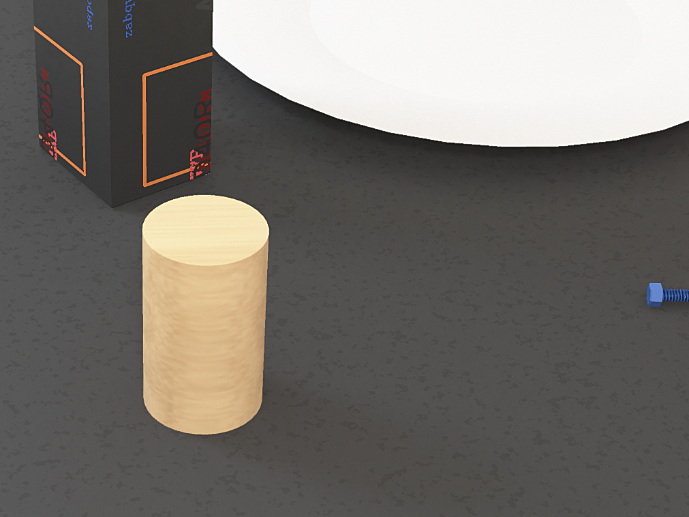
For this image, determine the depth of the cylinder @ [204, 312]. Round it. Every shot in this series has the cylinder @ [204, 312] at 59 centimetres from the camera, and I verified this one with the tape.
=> It's 59 centimetres away.
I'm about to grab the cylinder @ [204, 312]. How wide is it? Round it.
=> 4 centimetres wide.
